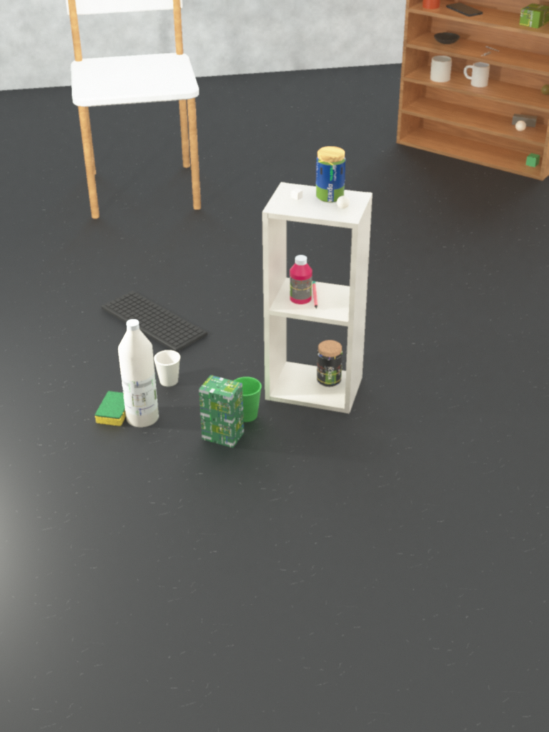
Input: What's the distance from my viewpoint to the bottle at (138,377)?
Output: 2.66 metres
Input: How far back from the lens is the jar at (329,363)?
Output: 2.82 metres
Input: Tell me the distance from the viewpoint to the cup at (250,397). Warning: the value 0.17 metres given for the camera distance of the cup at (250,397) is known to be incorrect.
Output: 2.71 metres
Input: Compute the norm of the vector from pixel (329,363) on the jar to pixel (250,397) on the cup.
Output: 0.26 metres
